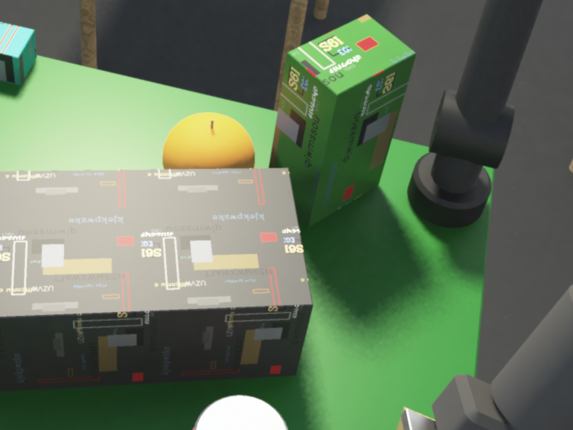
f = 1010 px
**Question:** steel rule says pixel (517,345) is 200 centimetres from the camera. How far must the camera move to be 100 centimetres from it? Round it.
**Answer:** That would be 100 centimetres.

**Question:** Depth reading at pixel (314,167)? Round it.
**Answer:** 102 centimetres from the camera.

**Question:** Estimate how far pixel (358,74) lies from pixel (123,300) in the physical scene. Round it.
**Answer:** It comes to 31 centimetres.

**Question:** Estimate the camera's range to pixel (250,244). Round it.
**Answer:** 91 centimetres from the camera.

